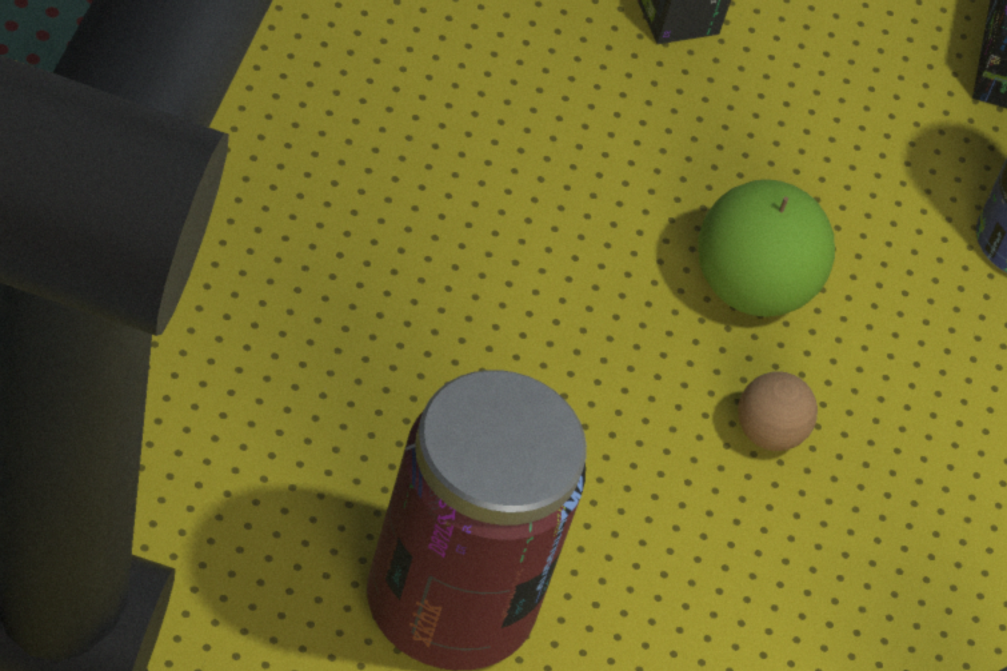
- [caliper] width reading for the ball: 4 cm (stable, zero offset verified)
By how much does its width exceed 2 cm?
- That would be 2 cm.
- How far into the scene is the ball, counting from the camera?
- The z-distance from the camera to the ball is 195 cm.
